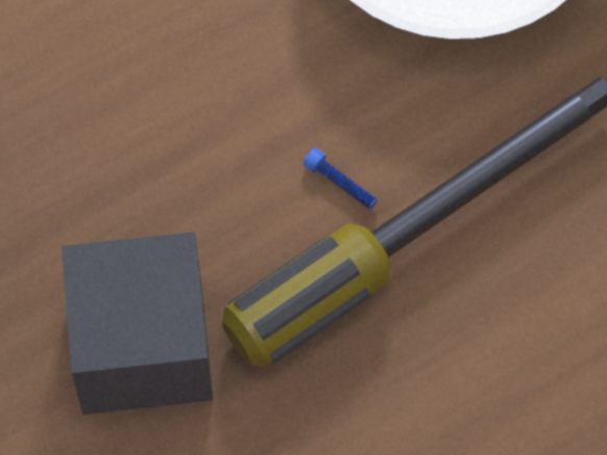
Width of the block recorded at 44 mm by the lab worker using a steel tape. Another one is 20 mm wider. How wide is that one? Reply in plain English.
Going by the figure you gave, it's 64 mm.

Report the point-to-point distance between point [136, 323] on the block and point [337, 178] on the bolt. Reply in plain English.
100 mm

